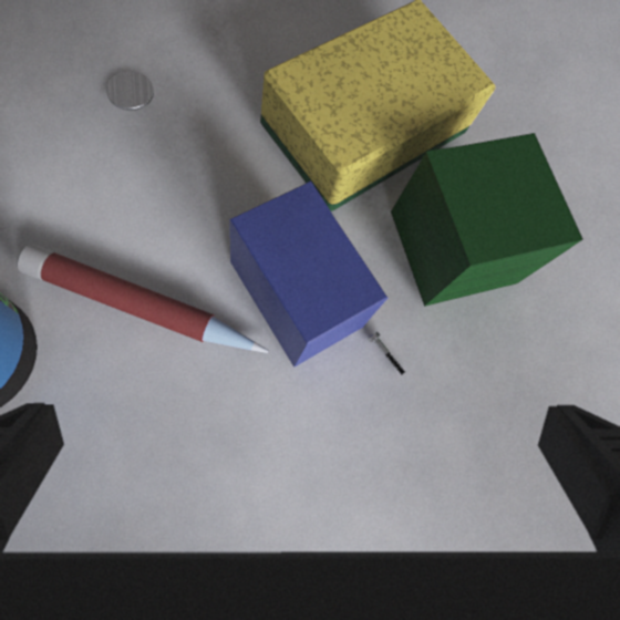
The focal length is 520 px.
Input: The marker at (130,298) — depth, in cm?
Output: 20.2 cm
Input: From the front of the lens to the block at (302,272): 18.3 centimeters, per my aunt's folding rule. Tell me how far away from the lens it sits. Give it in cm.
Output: 18.3 cm
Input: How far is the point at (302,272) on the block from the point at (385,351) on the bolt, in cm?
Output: 5.8 cm
